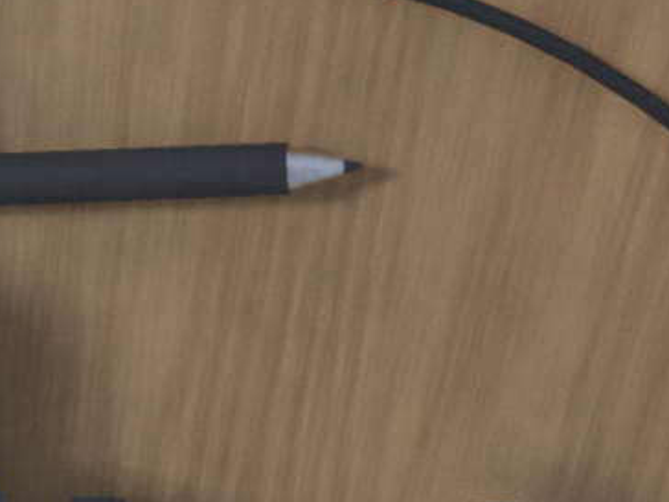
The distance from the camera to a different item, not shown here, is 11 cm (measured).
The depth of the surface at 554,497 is 21.9 cm.
